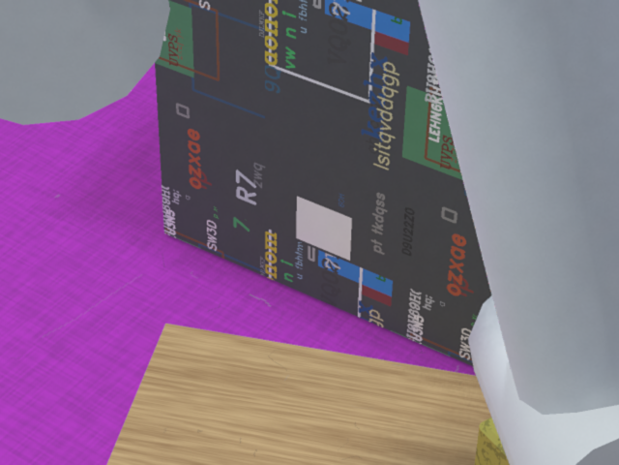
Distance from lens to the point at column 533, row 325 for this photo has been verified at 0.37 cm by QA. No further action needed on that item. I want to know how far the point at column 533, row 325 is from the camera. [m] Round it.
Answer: That 0.37 cm doesn't fit this picture. I'd estimate 0.37 m.
